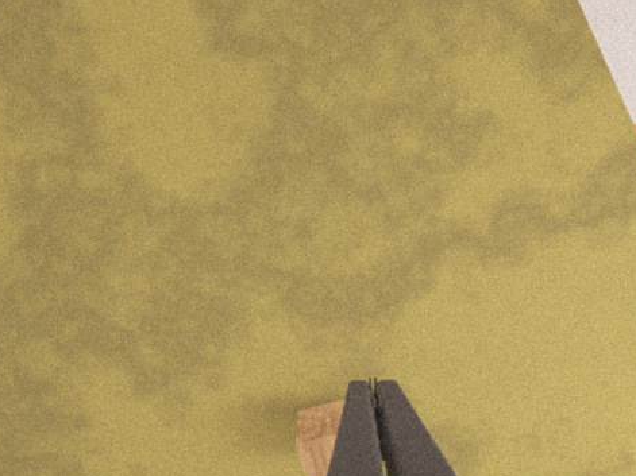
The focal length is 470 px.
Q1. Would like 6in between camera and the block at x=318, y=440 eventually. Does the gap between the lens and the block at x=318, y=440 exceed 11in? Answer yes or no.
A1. No.

